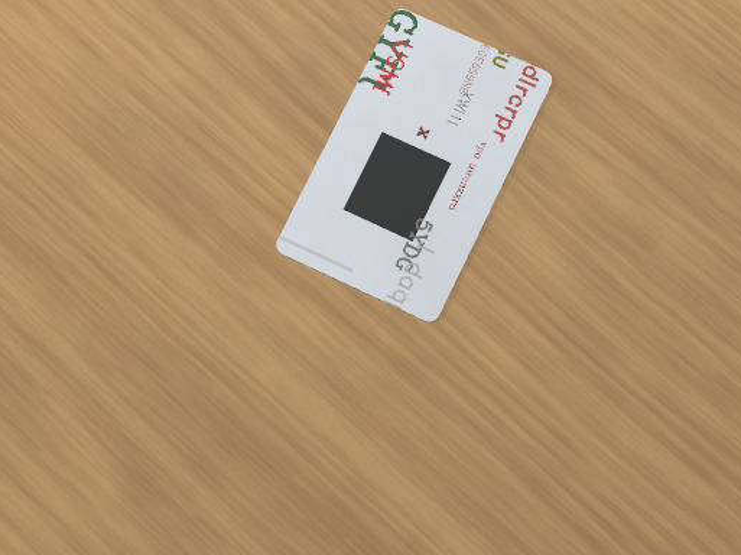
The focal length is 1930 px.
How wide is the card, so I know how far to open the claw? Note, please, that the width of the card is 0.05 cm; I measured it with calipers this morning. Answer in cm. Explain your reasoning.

0.05 cm can't be right, so I'll go by the picture.
Depth ≈ 58.5 cm
Edges: (336, 125), (493, 201)
Apparent size = √((493 - 336)² + (201 - 125)²) = 174 px
Physical size = depth × apparent size / focal length = 58.5 × 174 / 1930 = 5.3 cm
